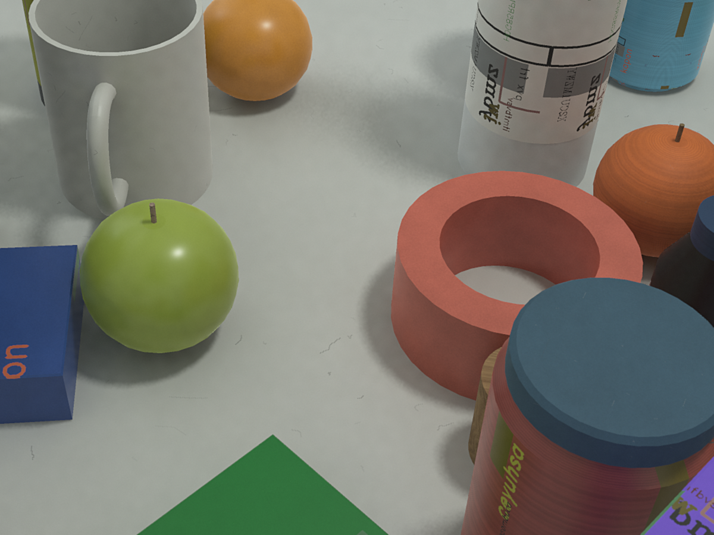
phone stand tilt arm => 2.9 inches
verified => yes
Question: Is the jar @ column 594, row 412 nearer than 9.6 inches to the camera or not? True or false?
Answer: false

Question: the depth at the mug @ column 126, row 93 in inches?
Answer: 20.9 inches

